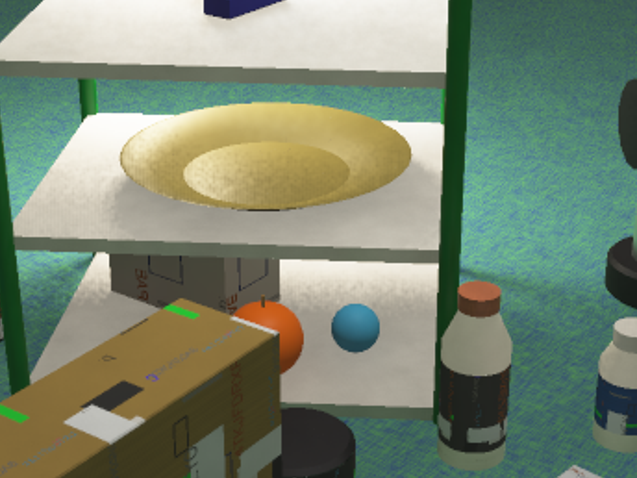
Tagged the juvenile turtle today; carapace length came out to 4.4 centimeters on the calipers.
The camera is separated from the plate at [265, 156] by 111.9 centimeters.
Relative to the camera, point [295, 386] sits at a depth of 105.1 centimeters.
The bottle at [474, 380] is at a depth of 93.3 centimeters.
